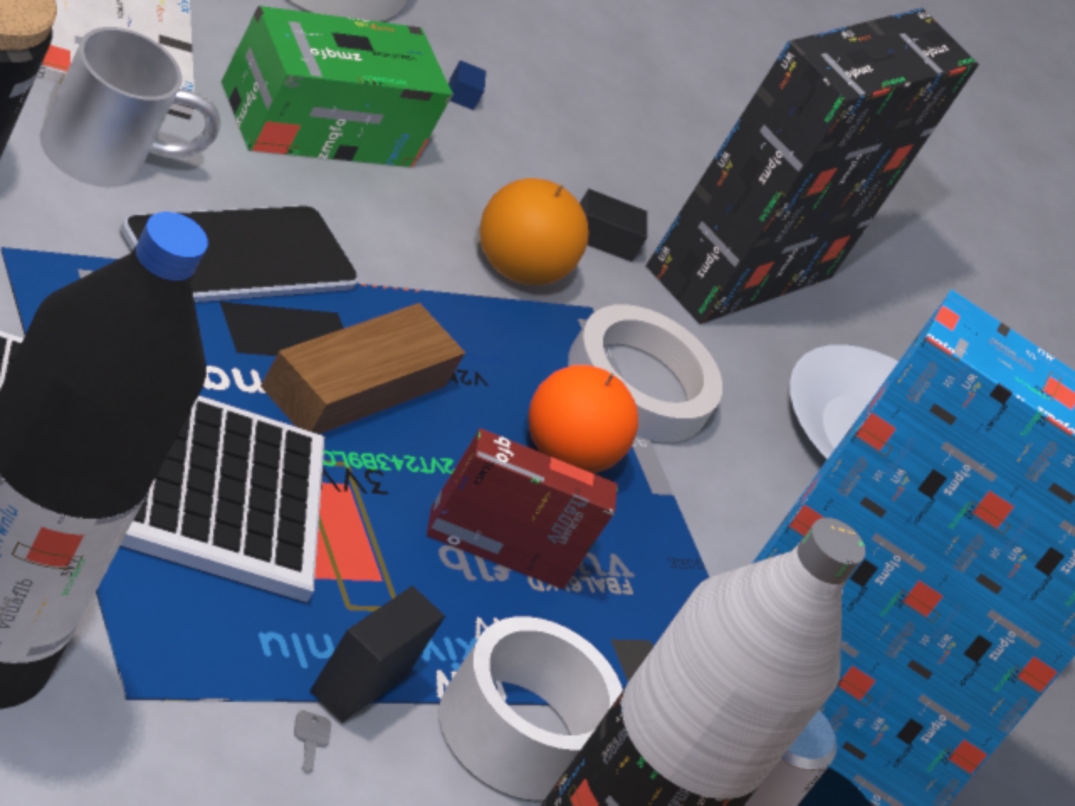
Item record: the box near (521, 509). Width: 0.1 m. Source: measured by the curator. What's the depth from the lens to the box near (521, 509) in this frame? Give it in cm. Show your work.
Physical size ≈ 10.0 cm (from the question)
Edges: (449, 480), (595, 539)
Apparent size = √((595 − 449)² + (539 − 480)²) = 157 px
Focal length ≈ 2970 px
Depth = focal length × physical size ÷ apparent size = 2970 × 10.0 ÷ 157 = 189.2 cm
